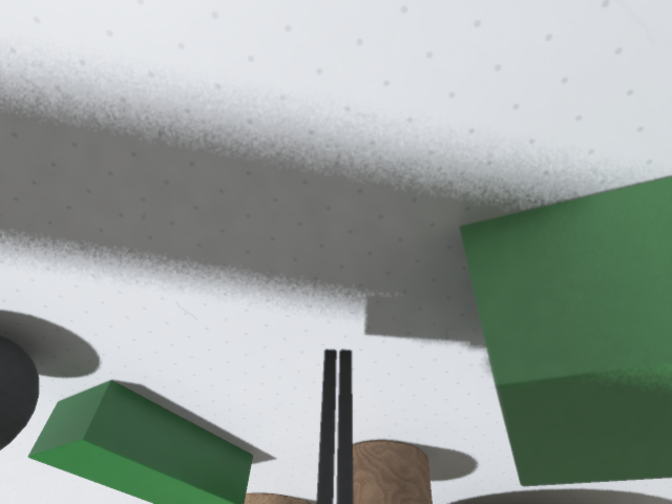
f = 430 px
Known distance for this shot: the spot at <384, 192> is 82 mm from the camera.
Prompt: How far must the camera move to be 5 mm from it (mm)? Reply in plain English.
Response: That comes to 77 mm.

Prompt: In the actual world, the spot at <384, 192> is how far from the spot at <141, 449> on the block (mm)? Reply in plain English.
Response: From the spot at <141, 449> on the block to the spot at <384, 192> it is 118 mm.

